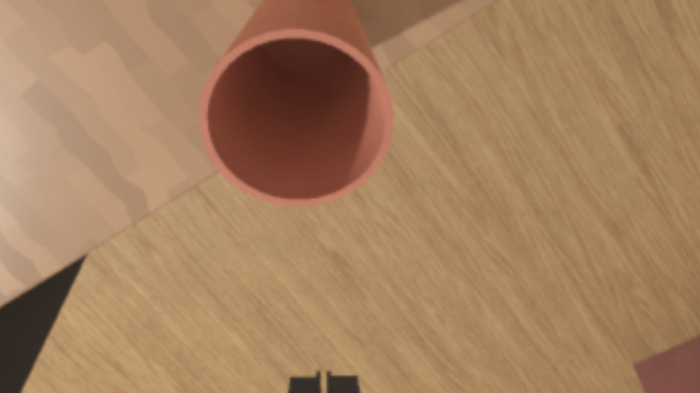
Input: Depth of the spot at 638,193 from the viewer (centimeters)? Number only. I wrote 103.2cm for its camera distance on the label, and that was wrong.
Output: 139.2
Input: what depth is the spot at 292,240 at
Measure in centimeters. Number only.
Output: 143.1
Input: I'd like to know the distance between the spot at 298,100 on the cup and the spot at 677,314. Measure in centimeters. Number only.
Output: 133.6
